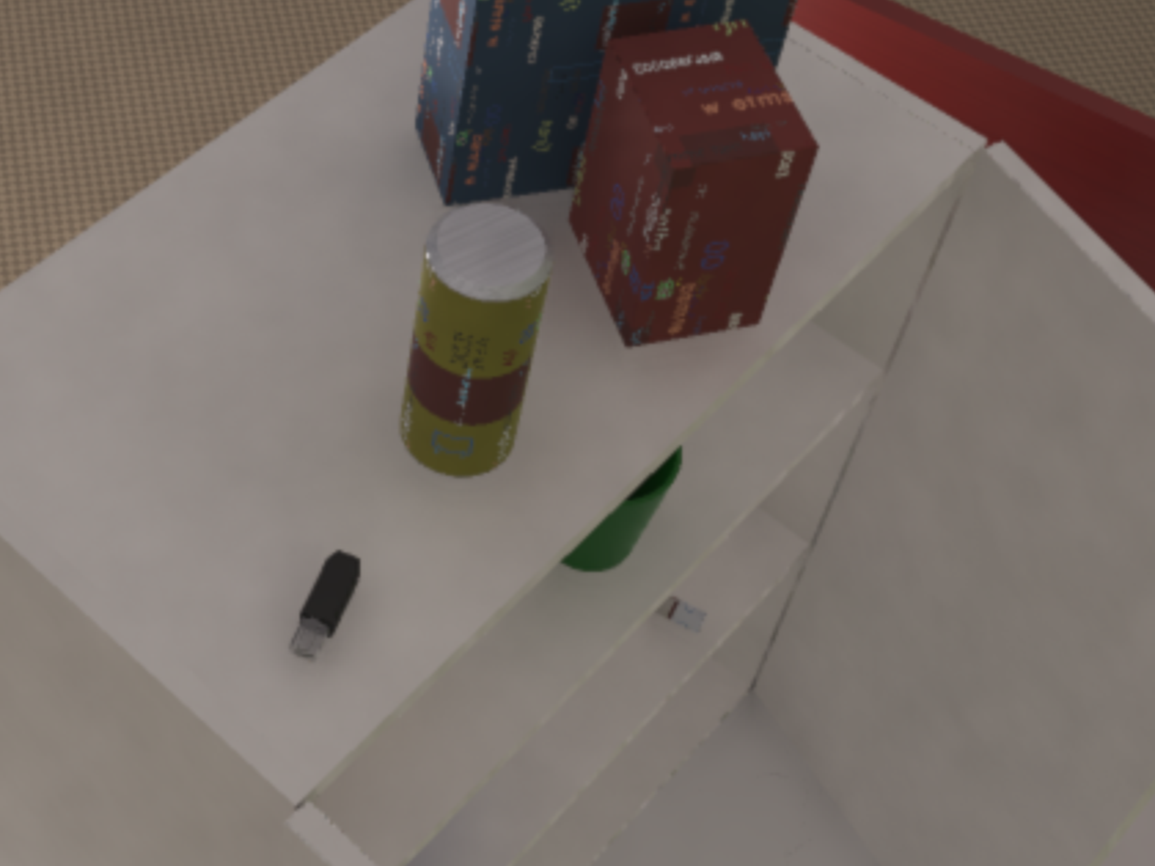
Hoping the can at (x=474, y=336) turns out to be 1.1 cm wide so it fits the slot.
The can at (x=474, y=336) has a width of 5.1 cm.
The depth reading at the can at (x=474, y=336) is 86.6 cm.
